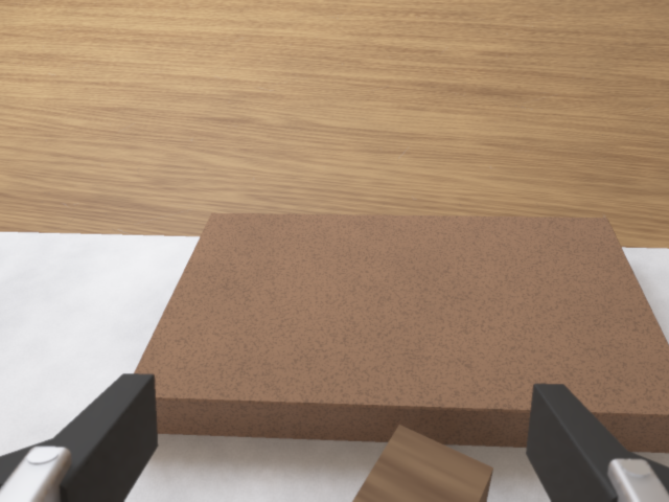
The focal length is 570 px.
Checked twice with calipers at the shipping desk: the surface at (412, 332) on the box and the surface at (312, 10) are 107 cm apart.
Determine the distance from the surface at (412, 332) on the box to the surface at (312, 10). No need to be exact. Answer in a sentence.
It comes to 107 cm.
